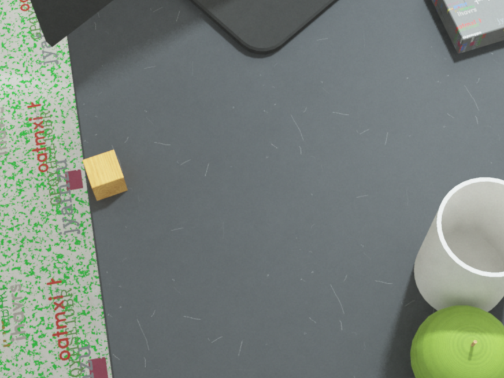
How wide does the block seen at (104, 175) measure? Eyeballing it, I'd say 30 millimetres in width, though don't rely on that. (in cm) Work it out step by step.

Distance ≈ 79.9 cm
Edges: (89, 180), (120, 169)
Size in the image = √((120 − 89)² + (180 − 169)²) = 33 px
Focal length ≈ 940 px
True size = distance × size in the image / focal length = 79.9 × 33 / 940 = 2.8 cm
